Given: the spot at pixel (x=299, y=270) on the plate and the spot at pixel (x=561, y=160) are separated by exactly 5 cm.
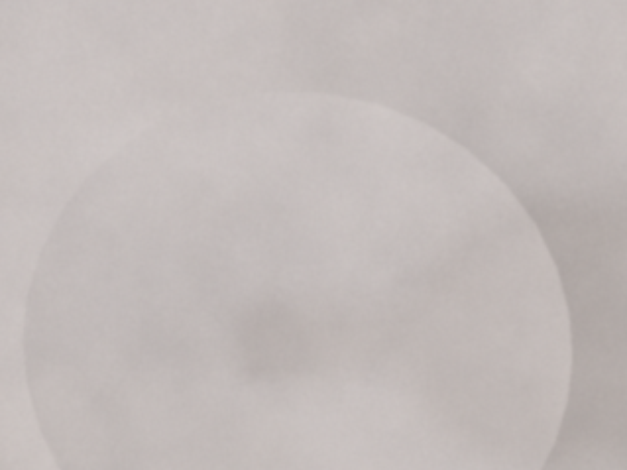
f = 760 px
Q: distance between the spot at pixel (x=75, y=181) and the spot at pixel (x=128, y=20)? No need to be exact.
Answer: 3 cm
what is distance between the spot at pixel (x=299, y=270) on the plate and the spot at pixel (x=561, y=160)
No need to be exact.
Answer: 5 cm
